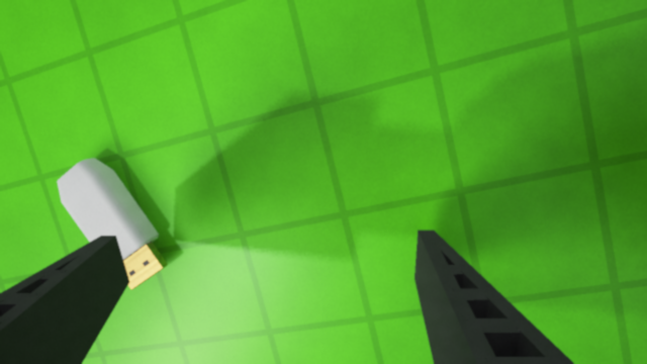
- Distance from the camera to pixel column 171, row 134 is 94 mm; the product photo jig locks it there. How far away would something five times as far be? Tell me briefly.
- That comes to 470 mm.
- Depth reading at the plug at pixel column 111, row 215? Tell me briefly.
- 92 mm.
